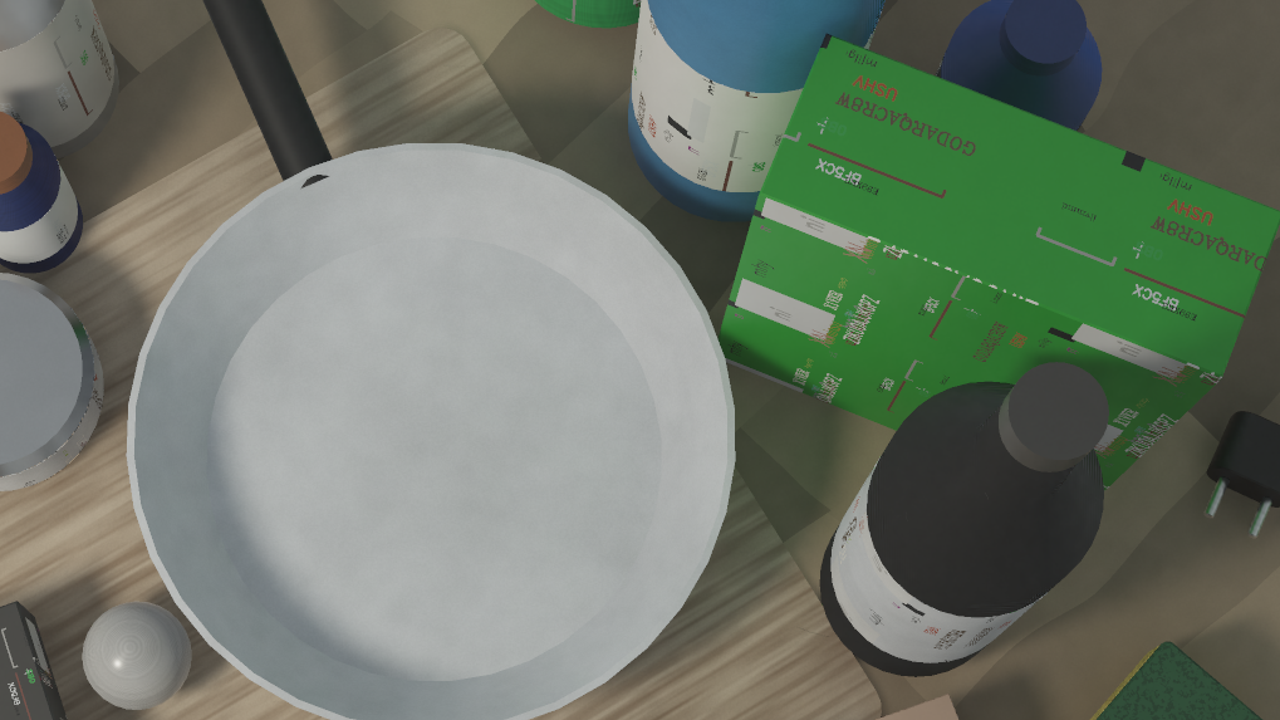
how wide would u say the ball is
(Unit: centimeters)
4.2 cm
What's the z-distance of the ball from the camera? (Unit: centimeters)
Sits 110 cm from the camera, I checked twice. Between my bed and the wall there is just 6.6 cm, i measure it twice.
110 cm
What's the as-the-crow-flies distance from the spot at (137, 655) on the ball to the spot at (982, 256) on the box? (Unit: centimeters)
38 cm
